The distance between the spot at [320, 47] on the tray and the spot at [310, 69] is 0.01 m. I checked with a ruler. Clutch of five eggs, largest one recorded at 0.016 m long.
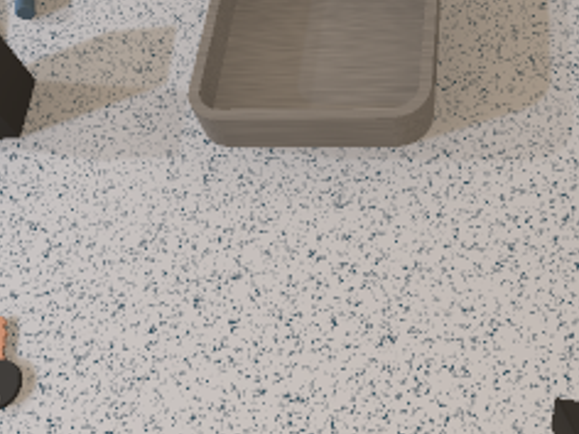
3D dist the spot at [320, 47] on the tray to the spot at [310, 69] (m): 0.01
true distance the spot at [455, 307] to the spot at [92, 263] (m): 0.116
